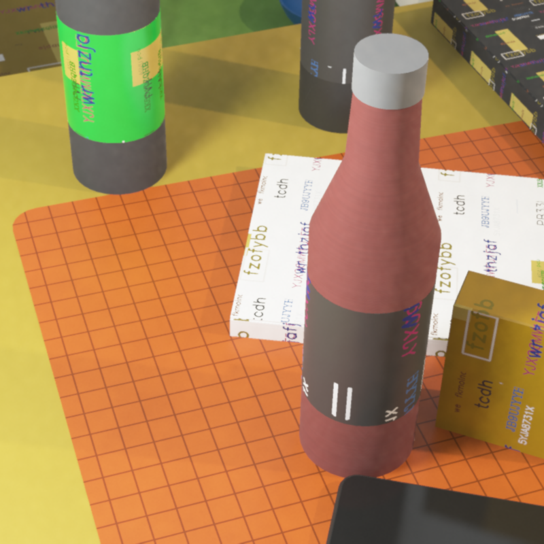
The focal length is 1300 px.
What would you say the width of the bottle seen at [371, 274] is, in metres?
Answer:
0.058
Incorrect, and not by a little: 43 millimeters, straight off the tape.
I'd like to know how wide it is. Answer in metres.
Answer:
0.043
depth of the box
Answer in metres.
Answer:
0.47
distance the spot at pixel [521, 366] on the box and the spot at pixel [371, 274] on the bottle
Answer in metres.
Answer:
0.084
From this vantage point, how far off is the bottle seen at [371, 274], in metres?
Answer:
0.418
